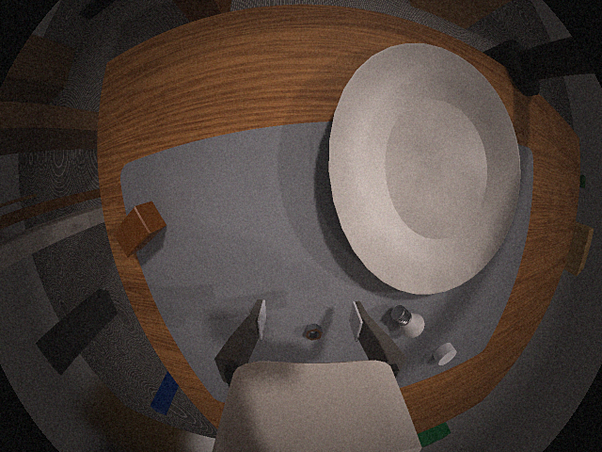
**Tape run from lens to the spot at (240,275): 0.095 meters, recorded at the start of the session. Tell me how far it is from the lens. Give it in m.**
0.095 meters.

